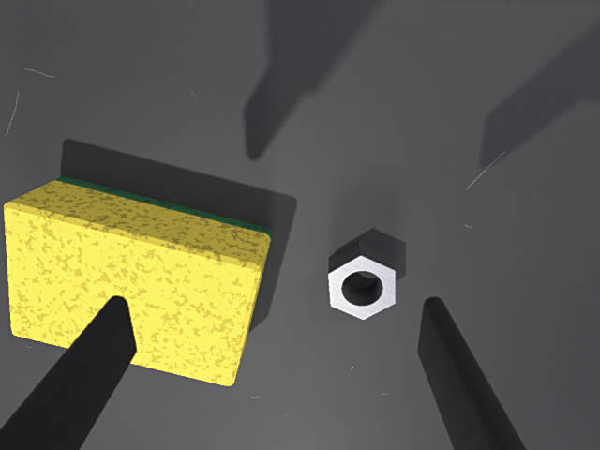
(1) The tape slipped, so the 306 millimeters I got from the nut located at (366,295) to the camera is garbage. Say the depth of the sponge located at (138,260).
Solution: Roughly 173 millimeters.
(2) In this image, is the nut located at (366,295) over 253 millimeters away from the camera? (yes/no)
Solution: No.
